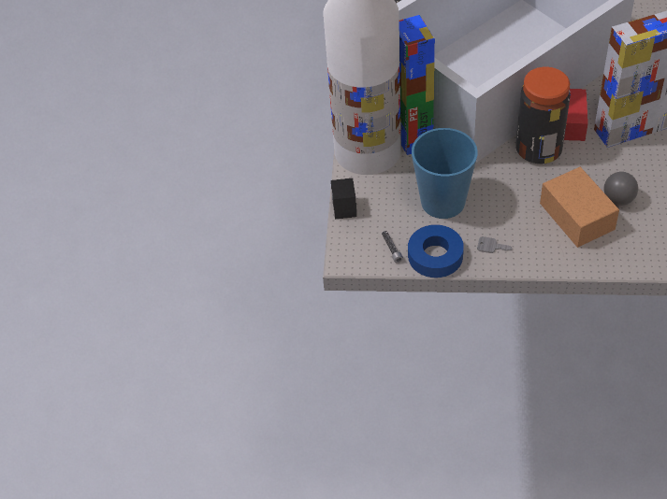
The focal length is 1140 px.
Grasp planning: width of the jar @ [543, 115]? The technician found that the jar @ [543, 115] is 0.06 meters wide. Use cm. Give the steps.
Real size = 6.0 cm (from the question)
So the width is 6.0 cm.
